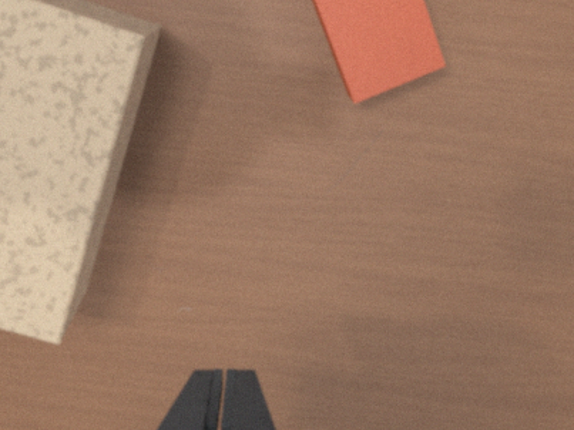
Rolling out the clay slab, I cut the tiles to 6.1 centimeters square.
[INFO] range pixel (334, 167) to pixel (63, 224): 9.1 centimeters.
